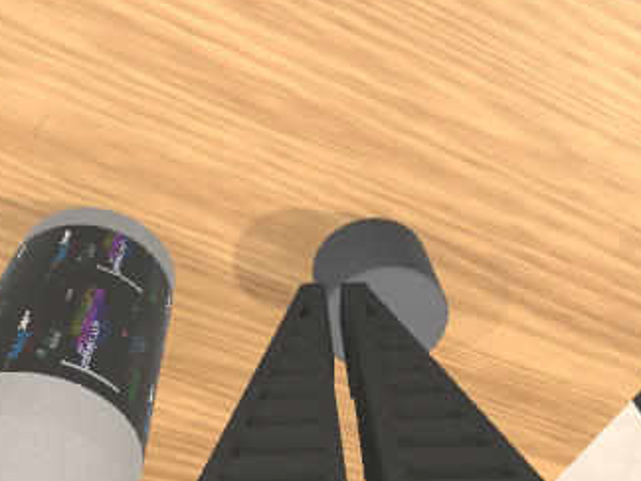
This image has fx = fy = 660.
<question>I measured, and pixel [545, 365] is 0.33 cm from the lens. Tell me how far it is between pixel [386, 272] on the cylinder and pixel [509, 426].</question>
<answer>About 0.157m.</answer>
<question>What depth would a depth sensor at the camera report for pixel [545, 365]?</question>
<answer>About 0.333m, going by the photo. Is 0.33 cm a typo?</answer>
